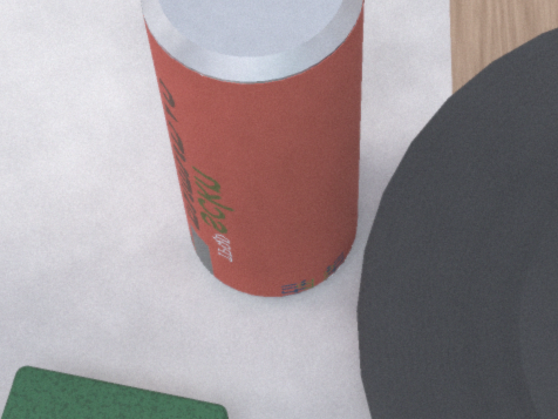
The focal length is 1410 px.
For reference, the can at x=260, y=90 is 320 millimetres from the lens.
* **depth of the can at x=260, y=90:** 320 millimetres
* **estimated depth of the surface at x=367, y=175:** 450 millimetres
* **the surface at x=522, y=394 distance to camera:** 409 millimetres
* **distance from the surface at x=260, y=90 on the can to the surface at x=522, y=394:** 142 millimetres
